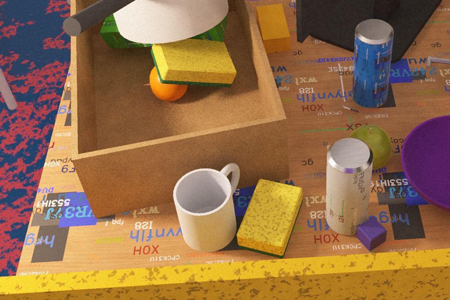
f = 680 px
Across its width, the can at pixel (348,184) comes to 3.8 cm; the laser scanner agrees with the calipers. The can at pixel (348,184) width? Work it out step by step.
Real span = 3.8 cm (as stated)
So the width is 3.8 cm.
